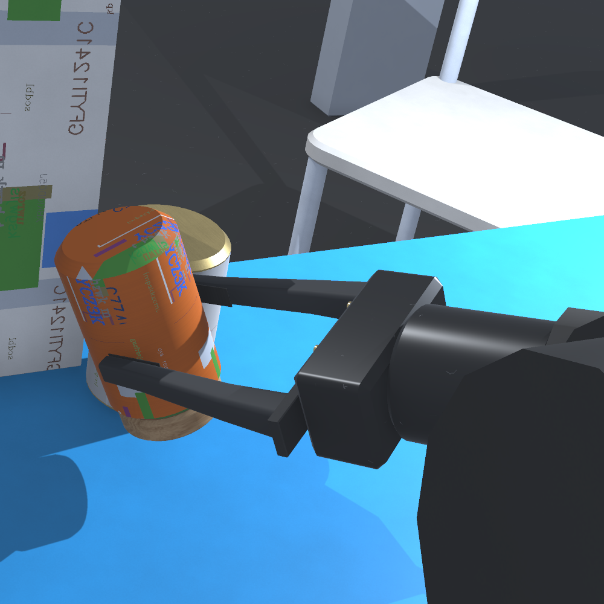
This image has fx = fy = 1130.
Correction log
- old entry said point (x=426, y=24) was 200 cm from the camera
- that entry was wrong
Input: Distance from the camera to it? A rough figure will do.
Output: 278 cm
